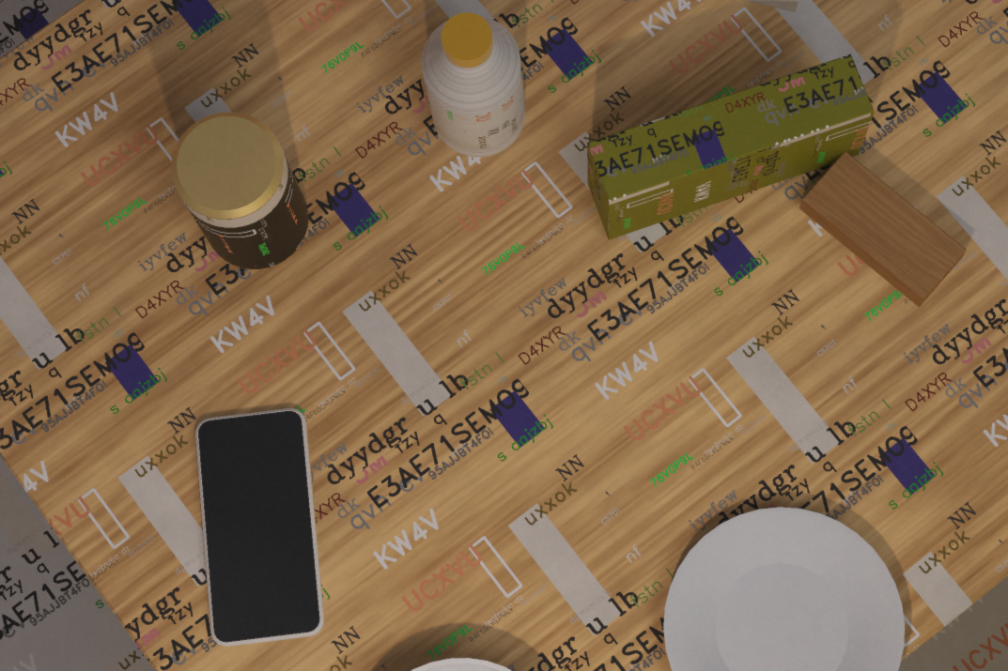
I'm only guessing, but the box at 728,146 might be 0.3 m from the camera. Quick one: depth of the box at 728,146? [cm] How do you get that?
Actual size ≈ 17.8 cm
Endpoints: (592, 193), (868, 99)
Apparent size = √((868 − 592)² + (193 − 99)²) = 292 px
Focal length ≈ 2200 px
Distance = focal length × actual size ÷ apparent size = 2200 × 17.8 ÷ 292 = 134.1 cm
